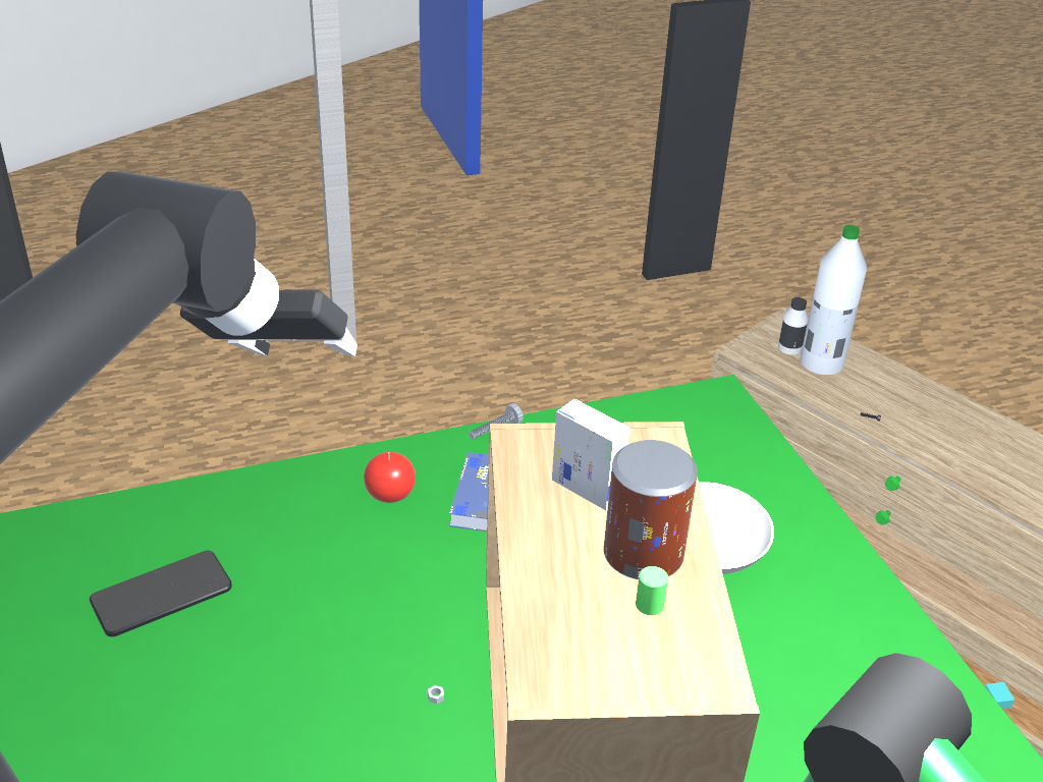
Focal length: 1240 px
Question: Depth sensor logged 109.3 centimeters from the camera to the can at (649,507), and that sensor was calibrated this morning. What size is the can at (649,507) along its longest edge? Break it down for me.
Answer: Distance = 109.3 cm (your figure)
Opposite edges: (642, 569), (658, 440)
Span in the image = sqrt((658 - 642)^2 + (569 - 440)^2) = 130 px
Physical span = distance * span in the image / focal length = 109.3 * 130 / 1240 = 11.5 cm
